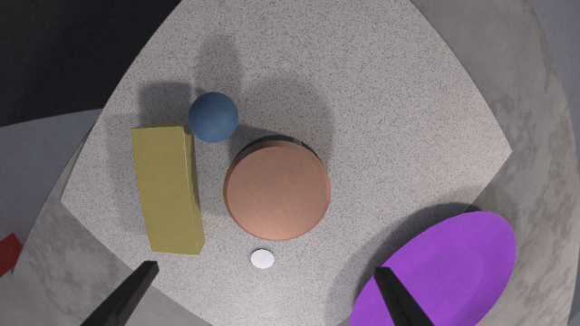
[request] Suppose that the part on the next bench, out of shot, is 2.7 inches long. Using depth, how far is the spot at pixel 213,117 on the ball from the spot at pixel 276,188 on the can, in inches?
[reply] 2.8 inches
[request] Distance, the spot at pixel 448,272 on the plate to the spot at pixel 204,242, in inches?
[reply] 11.3 inches
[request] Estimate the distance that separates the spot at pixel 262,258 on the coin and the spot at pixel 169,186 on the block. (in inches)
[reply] 4.5 inches
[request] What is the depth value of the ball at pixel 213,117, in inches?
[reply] 7.1 inches
